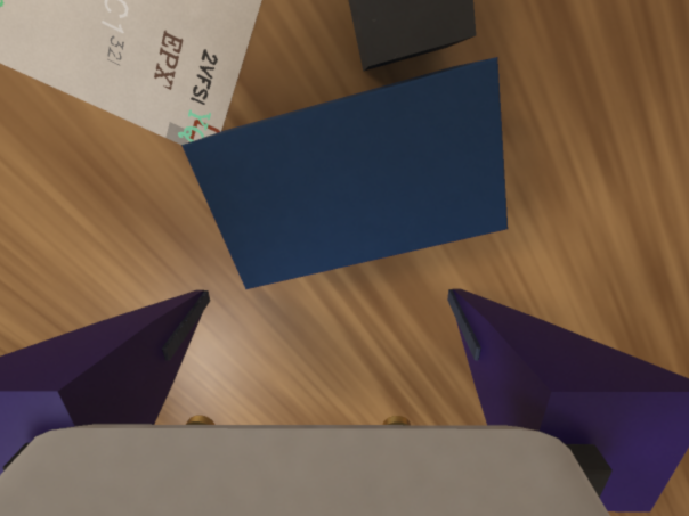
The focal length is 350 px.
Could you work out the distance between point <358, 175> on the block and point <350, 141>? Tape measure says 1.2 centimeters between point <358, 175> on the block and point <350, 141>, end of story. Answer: The answer is 1.2 centimeters.
